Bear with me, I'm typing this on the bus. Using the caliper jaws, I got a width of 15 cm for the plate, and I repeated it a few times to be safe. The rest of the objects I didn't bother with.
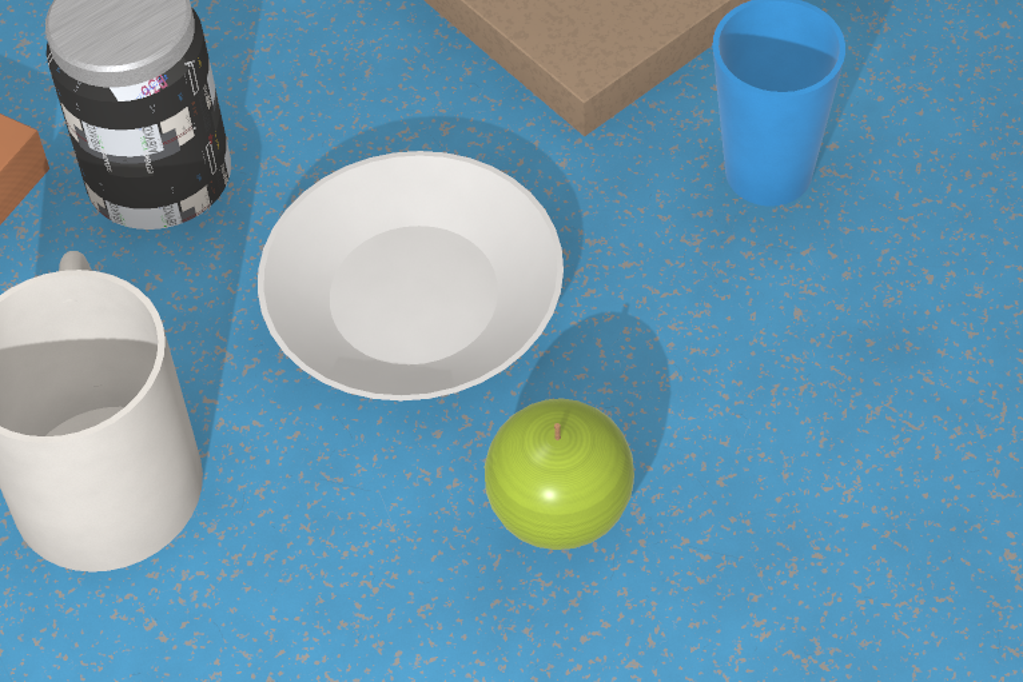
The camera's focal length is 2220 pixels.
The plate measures 15 cm across.
